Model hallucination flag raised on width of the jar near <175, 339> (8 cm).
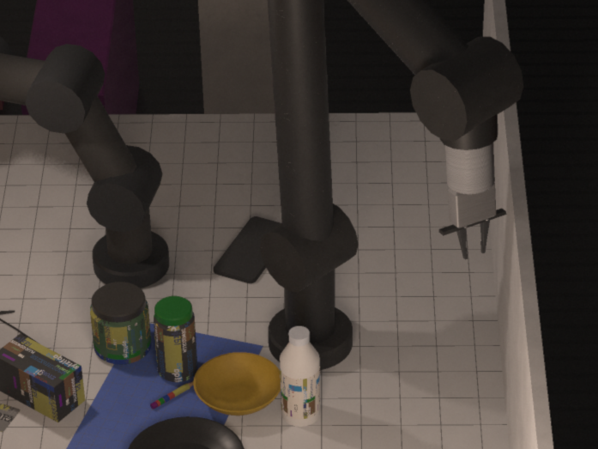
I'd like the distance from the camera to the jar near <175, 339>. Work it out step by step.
Actual span ~ 5.9 cm
Edges: (155, 340), (195, 337)
Span in the image = sqrt((195 - 155)**2 + (340 - 337)**2) = 40 px
Focal length ~ 2190 px
Depth = focal length * actual span / span in the image = 2190 * 5.9 / 40 = 323.0 cm
